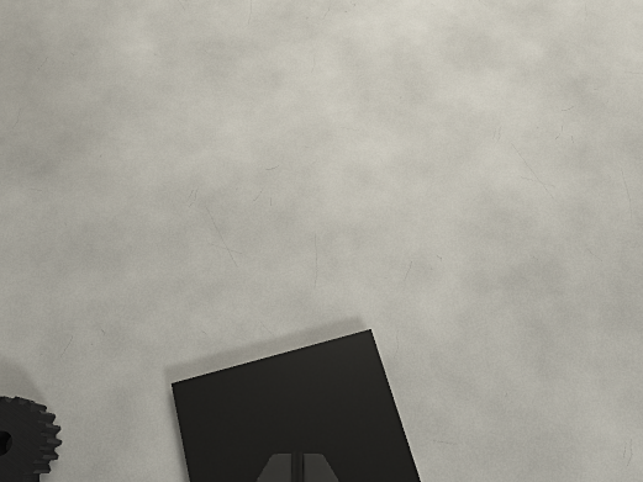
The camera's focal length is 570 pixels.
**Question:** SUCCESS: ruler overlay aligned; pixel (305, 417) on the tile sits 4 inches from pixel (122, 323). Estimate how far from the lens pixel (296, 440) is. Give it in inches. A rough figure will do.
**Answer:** 10 inches

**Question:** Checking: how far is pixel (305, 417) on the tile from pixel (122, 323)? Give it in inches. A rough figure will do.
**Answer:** 4 inches

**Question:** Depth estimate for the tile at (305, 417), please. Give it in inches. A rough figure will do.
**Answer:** 10 inches

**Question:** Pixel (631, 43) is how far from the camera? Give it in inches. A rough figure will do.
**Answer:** 14 inches

